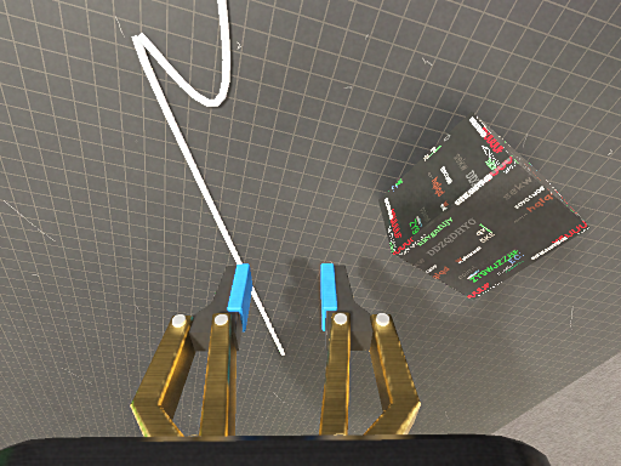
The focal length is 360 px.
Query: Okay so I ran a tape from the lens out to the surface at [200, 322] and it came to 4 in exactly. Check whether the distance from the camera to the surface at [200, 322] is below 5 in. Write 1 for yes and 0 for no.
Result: 1
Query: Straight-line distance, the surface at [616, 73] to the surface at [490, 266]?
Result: 3 in
